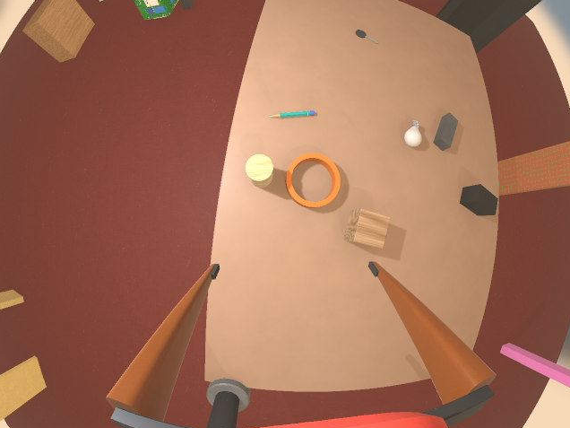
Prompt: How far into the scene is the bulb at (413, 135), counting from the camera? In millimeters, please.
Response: 400 mm

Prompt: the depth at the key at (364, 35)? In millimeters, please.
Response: 439 mm

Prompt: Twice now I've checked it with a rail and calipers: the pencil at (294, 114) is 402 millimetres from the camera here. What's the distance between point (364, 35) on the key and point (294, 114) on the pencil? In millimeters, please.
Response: 298 mm

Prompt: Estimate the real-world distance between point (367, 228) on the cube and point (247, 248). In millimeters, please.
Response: 199 mm

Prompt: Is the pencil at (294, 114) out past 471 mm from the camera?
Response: no

